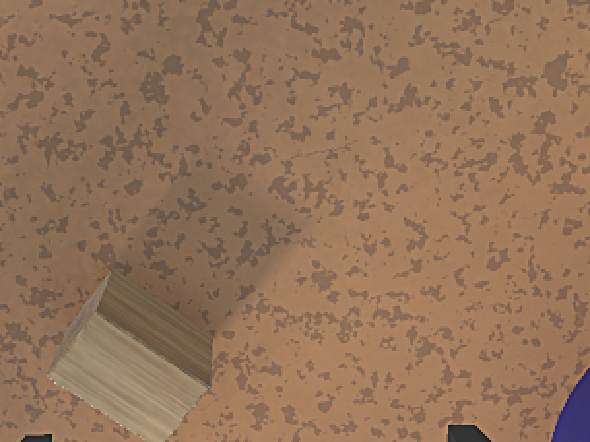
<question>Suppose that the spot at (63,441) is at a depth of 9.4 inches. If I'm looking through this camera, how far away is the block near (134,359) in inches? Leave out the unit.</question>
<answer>8</answer>
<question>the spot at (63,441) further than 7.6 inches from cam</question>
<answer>Yes</answer>
